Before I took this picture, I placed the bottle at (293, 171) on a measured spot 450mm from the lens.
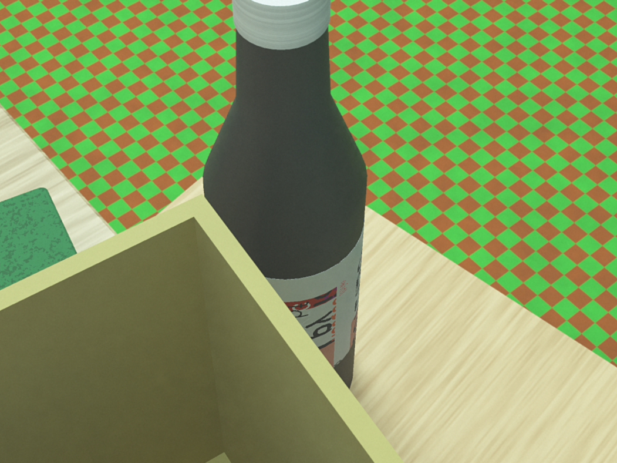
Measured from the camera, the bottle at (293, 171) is 450mm away.
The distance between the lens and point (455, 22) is 2121mm.
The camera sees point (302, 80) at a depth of 420mm.
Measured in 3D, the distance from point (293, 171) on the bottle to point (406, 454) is 214mm.
